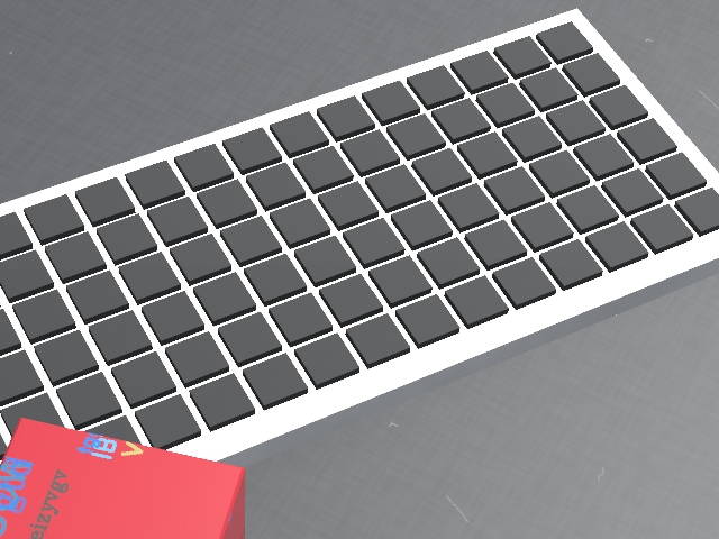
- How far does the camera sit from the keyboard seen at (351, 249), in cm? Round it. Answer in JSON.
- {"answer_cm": 64}
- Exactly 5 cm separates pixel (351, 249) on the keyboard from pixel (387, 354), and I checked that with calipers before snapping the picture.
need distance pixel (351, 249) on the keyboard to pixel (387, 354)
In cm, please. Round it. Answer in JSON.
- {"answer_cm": 5}
